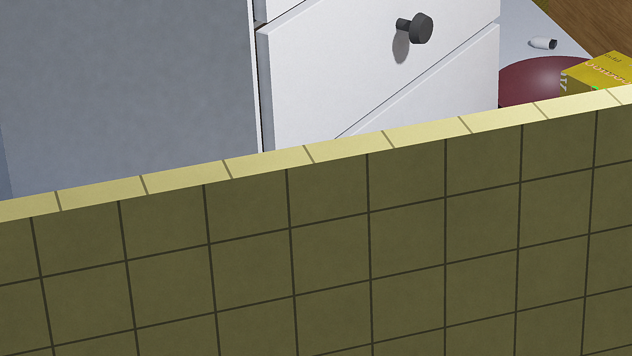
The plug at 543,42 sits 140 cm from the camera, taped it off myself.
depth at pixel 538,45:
140 cm.
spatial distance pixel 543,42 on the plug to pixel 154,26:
54 cm.
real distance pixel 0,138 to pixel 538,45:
51 cm.
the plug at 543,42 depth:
140 cm.
